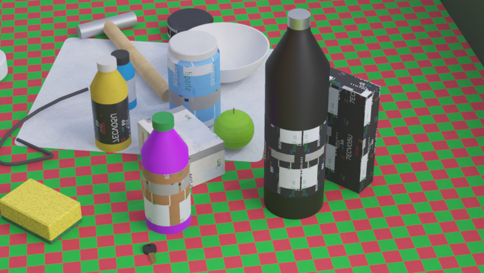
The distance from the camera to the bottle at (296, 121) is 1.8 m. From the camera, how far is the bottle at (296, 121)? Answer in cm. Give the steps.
Distance from the camera ≈ 180.0 cm (from the question)
There's nothing to calculate: the depth is 180.0 cm.
